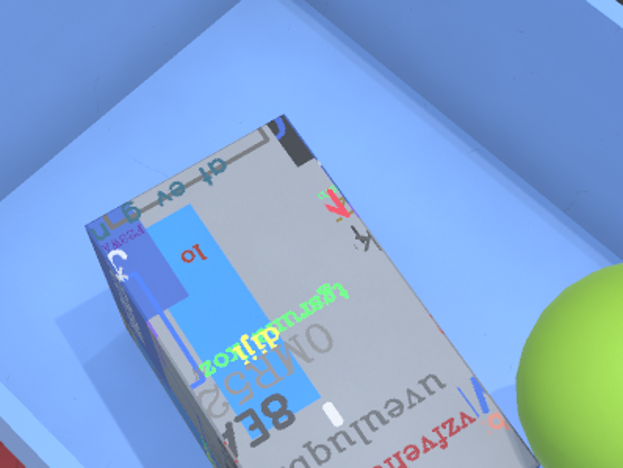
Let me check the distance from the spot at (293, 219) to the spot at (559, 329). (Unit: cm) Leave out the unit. 9
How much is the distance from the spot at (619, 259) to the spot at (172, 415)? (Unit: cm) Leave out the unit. 16.4
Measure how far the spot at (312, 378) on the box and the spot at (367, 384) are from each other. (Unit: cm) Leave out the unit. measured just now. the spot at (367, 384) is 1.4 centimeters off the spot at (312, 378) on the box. 1.4
